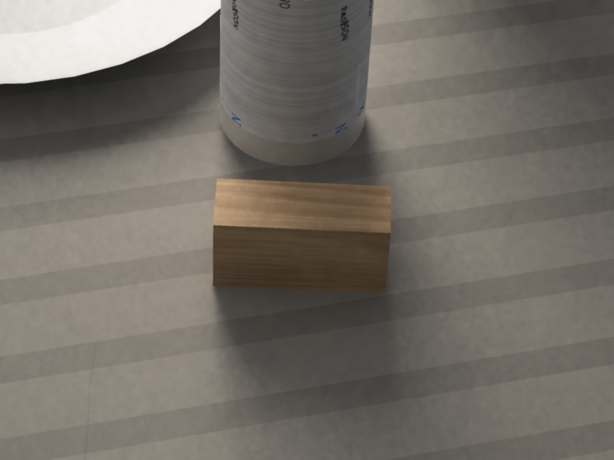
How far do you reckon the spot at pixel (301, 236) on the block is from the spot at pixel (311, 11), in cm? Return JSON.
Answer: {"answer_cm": 9.9}
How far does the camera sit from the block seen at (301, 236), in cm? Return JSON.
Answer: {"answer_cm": 93.2}
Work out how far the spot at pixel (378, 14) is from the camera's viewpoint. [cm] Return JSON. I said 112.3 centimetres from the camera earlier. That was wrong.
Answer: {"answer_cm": 108.9}
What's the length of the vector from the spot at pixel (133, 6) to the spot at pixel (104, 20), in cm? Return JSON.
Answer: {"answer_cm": 1.8}
